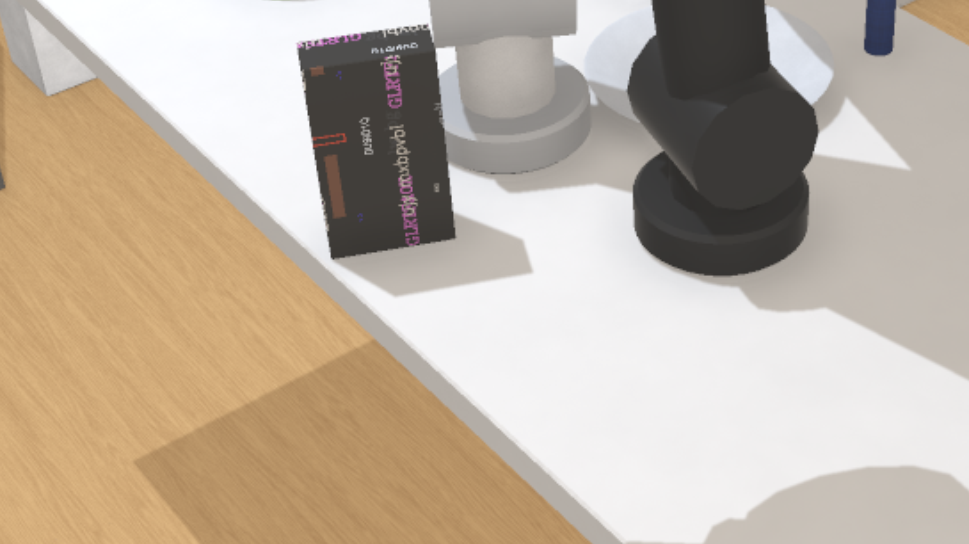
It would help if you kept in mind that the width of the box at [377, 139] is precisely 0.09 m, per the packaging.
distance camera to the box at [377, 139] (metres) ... 1.27
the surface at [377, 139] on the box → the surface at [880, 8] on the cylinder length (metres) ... 0.46
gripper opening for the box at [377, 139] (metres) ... 0.09
